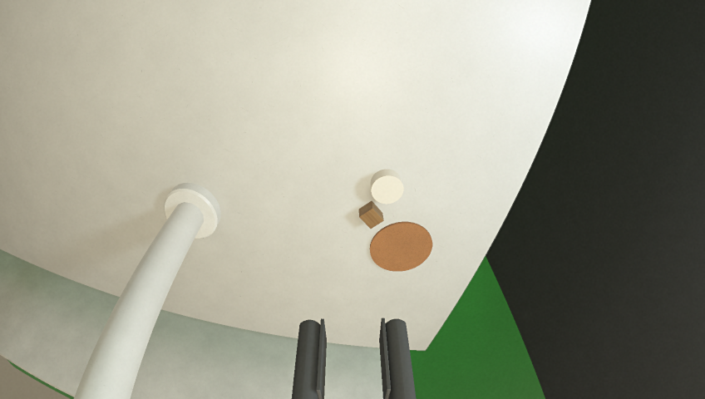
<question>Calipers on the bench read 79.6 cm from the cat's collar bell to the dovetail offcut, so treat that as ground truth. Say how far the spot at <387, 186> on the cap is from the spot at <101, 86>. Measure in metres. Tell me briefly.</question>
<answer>The spot at <387, 186> on the cap and the spot at <101, 86> are 0.431 m apart.</answer>
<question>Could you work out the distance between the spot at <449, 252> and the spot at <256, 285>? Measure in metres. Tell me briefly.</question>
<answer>Going straight from the spot at <449, 252> to the spot at <256, 285> covers 0.334 m.</answer>
